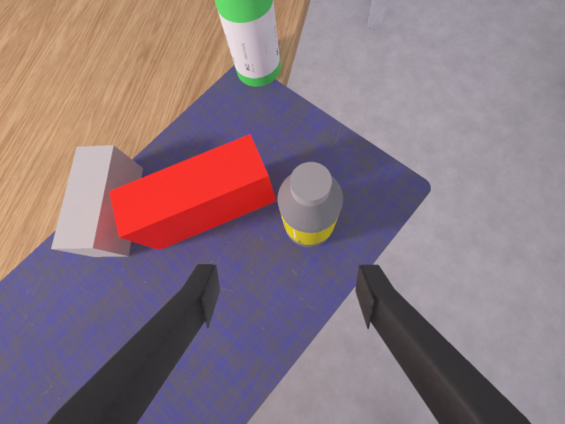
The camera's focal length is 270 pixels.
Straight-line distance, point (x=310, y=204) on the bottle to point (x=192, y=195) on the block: 4.6 in.
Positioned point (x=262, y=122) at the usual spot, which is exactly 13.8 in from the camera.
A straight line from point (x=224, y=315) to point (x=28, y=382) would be 8.3 in long.
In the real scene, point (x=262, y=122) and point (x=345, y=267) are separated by 8.1 in, point to point.
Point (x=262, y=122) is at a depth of 13.8 in.
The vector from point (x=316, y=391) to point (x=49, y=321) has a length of 30.8 in.
